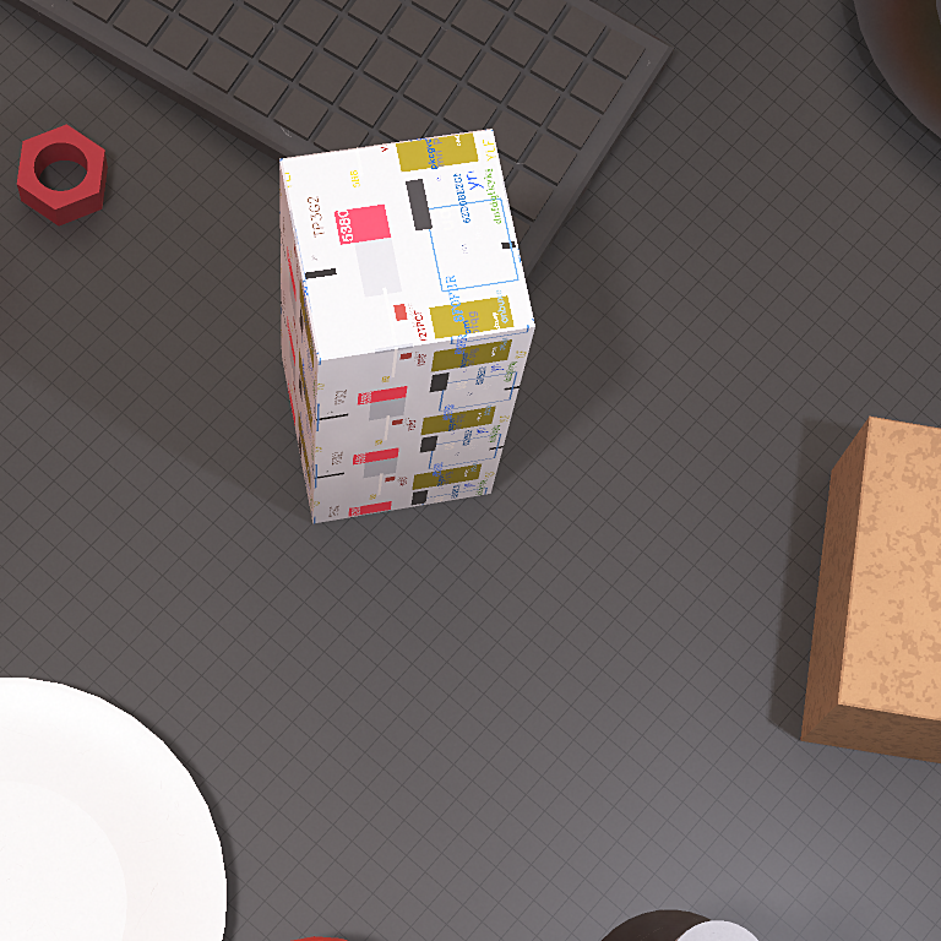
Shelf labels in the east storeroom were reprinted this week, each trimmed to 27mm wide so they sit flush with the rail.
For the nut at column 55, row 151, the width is 36mm.
